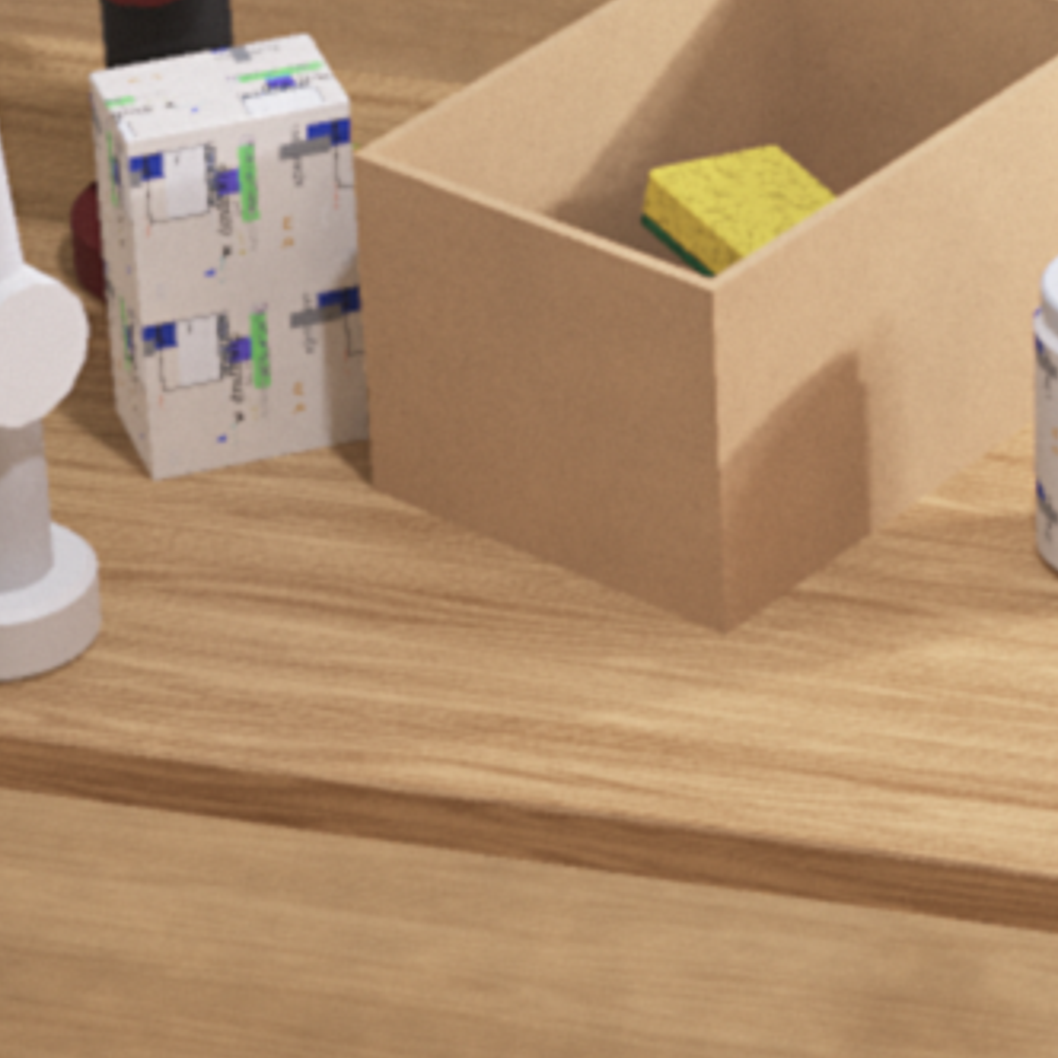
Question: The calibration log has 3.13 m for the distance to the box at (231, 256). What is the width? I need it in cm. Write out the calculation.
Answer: Depth = 313.0 cm (from the question)
Edge pixels: (108, 267), (356, 247)
Apparent span = √((356 − 108)² + (267 − 247)²) = 249 px
Focal length ≈ 7110 px
Real span = depth × apparent span ÷ focal length = 313.0 × 249 ÷ 7110 = 11.0 cm
